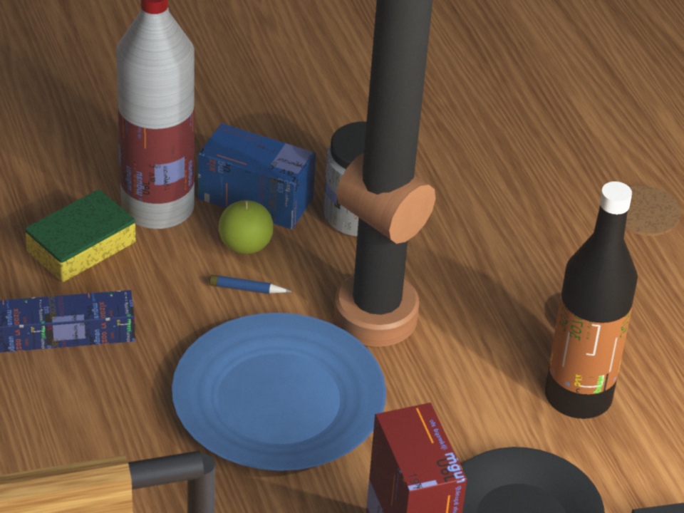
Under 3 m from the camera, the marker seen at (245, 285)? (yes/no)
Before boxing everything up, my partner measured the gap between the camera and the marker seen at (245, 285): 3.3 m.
no
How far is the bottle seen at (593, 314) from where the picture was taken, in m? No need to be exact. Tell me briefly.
The camera is 3 m from the bottle seen at (593, 314).
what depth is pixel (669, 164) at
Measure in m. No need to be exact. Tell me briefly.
Depth: 3.6 m.
